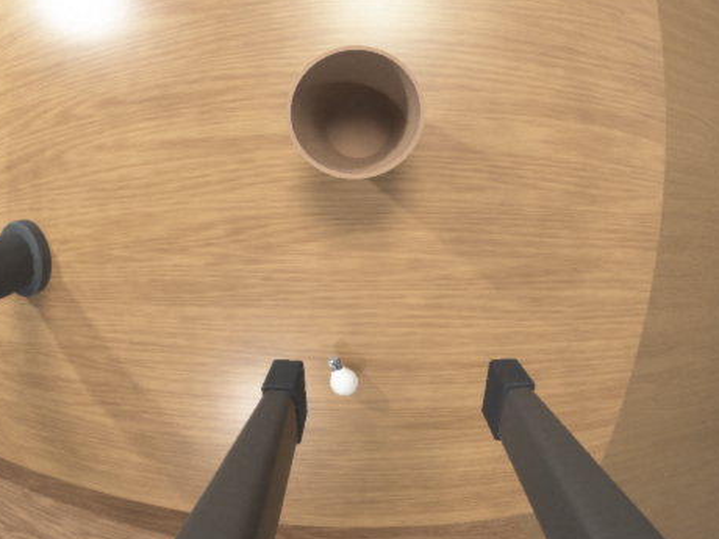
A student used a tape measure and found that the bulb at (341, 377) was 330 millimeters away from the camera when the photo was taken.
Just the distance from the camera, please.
330 millimeters
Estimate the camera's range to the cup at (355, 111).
291 millimeters
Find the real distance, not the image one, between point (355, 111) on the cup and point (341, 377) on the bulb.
221 millimeters
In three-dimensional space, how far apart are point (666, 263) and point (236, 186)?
1162 millimeters
